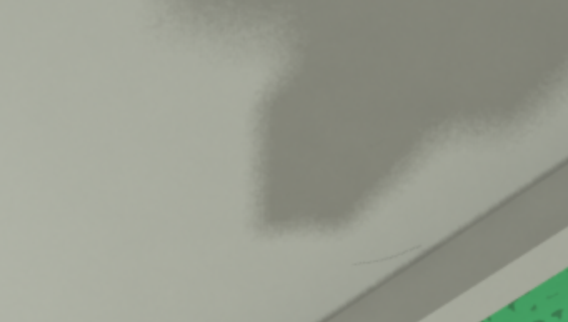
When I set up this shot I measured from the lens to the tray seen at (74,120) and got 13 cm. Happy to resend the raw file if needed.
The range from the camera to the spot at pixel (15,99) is 13 cm.
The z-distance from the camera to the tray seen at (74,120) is 13 cm.
